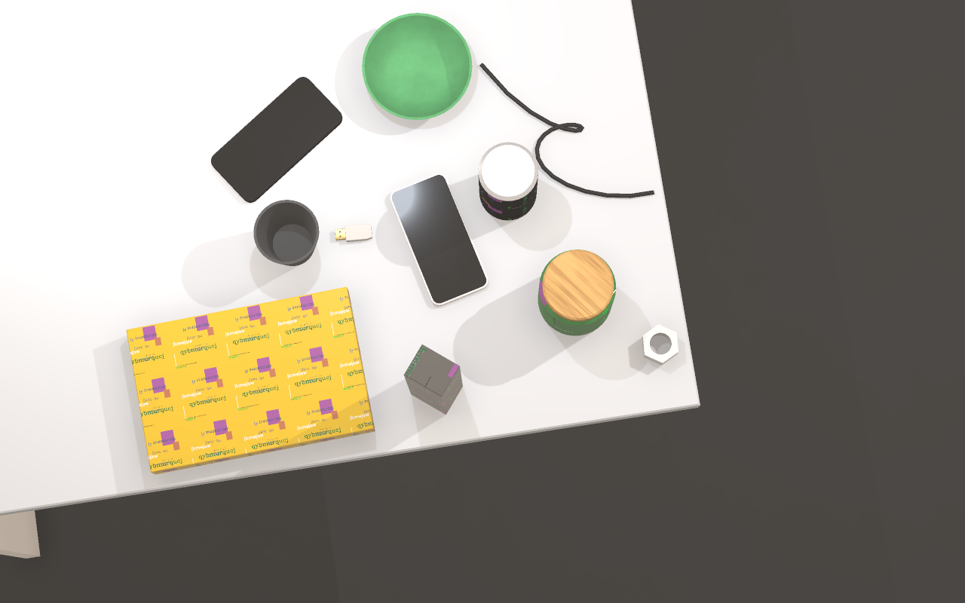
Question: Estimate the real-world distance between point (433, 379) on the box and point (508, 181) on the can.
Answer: 25 centimeters

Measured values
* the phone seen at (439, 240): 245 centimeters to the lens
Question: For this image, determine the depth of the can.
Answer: 235 centimeters

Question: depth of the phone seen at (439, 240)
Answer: 245 centimeters

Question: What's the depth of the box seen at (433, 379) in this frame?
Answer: 225 centimeters

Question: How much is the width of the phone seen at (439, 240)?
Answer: 7 centimeters

